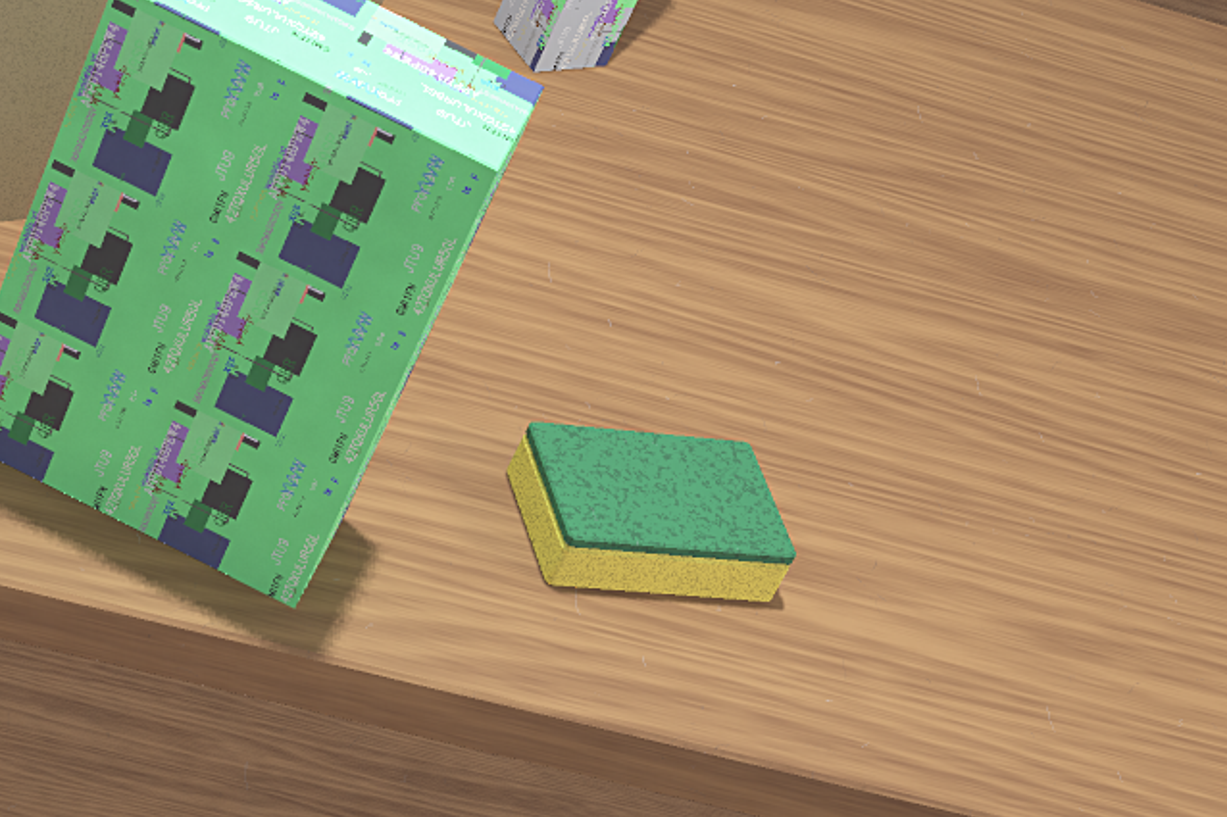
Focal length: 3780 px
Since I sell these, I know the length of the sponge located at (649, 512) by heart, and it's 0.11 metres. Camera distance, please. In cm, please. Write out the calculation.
Real size = 11.0 cm (as stated)
Opposite edges: (517, 500), (783, 525)
Size in the image = sqrt((783 - 517)^2 + (525 - 500)^2) = 267 px
Distance = focal length * real size / size in the image = 3780 * 11.0 / 267 = 155.7 cm
